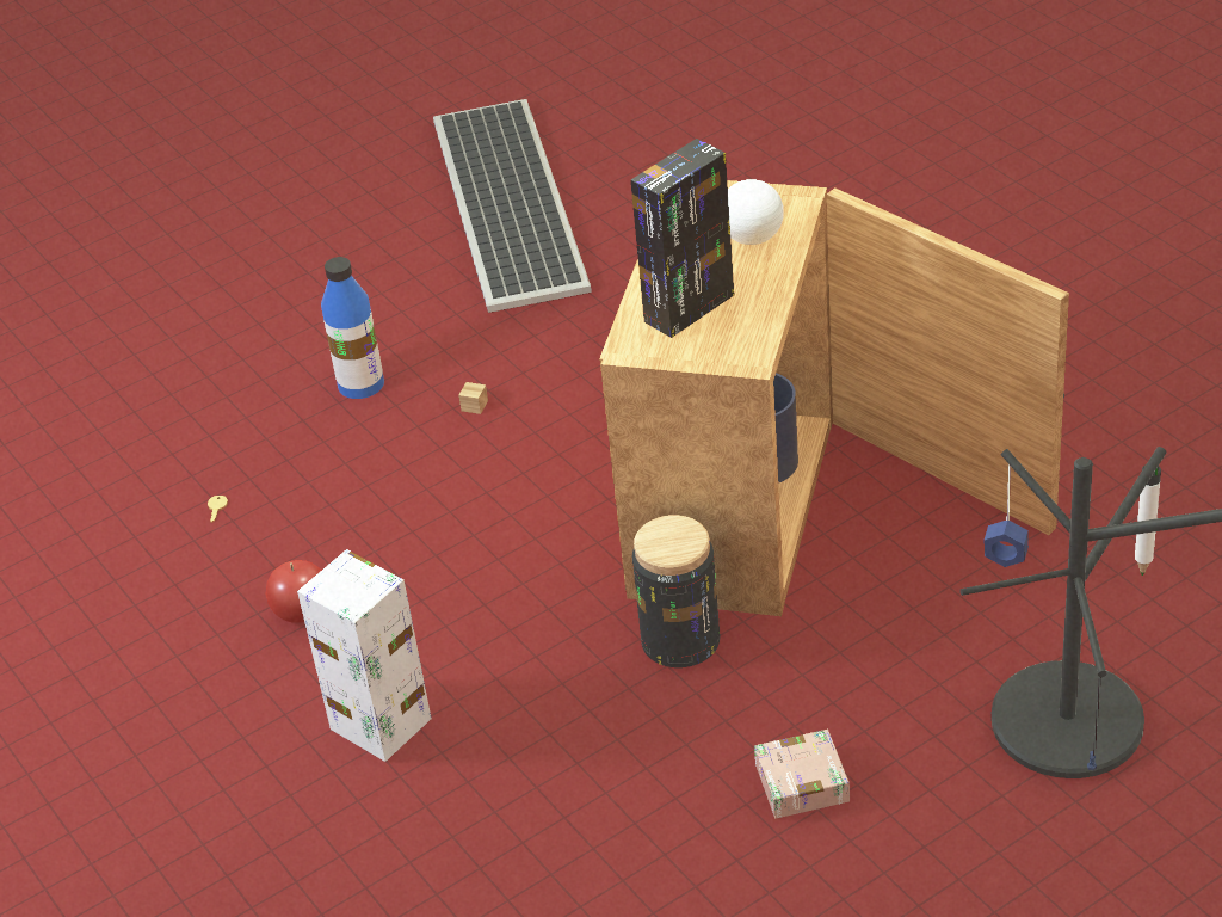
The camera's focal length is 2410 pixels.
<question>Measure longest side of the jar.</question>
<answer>0.5 ft</answer>
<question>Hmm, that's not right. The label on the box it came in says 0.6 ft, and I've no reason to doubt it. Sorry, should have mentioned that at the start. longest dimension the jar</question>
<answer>0.6 ft</answer>
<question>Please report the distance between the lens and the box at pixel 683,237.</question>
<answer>8.7 ft</answer>
